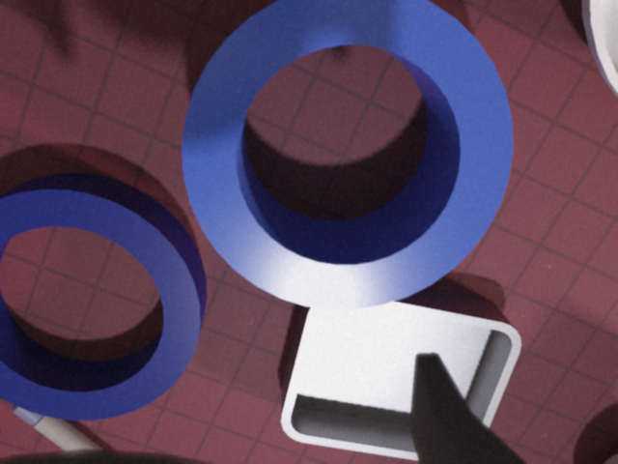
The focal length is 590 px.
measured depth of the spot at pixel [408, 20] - 7 inches.
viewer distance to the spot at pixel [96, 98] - 9 inches.
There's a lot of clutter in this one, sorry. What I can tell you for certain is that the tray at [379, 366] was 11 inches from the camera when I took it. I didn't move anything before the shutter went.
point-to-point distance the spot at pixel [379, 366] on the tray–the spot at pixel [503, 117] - 5 inches.
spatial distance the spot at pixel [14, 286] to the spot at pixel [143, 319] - 2 inches.
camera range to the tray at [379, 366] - 11 inches.
